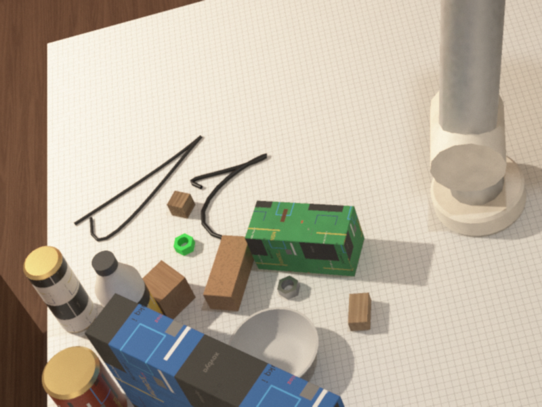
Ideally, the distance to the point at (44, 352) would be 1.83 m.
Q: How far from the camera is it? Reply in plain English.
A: Roughly 2.69 m.
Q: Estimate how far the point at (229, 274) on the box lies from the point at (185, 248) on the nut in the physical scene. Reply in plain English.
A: Close to 0.1 m.
